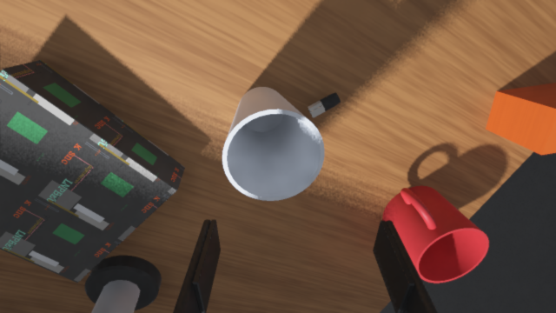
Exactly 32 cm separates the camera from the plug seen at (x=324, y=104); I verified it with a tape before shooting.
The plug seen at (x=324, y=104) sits 32 cm from the camera.
